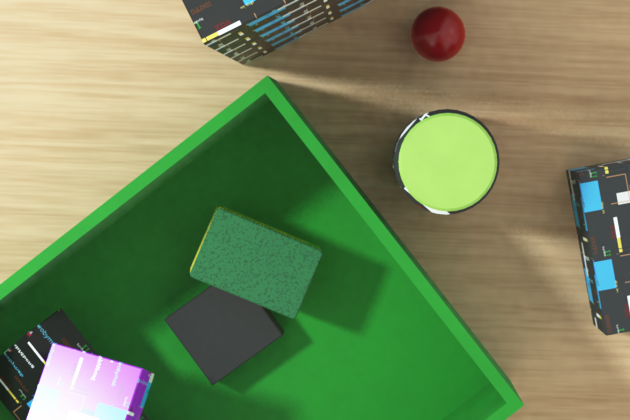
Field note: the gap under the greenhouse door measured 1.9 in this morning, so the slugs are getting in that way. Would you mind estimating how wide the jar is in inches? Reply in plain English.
My estimate is 3 in.

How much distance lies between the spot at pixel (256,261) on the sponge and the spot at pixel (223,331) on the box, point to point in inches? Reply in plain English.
They're about 2.8 in apart.

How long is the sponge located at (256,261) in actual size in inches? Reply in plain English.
3.4 in.

